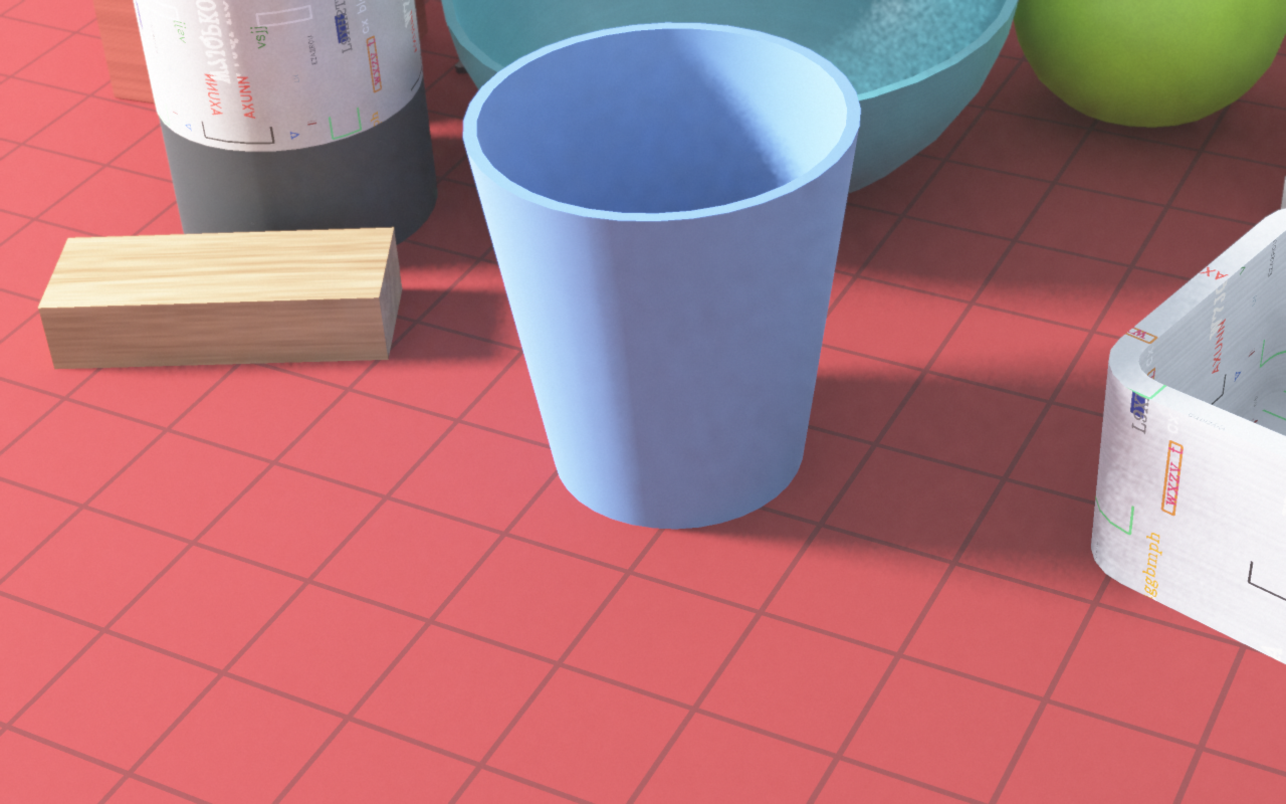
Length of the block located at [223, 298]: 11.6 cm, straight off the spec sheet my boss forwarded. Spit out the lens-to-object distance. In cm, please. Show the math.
True span ~ 11.6 cm (from the question)
Endpoints: (39, 304), (401, 293)
Span in the image = sqrt((401 - 39)**2 + (304 - 293)**2) = 362 px
Focal length ~ 2170 px
Depth = focal length * true span / span in the image = 2170 * 11.6 / 362 = 69.5 cm
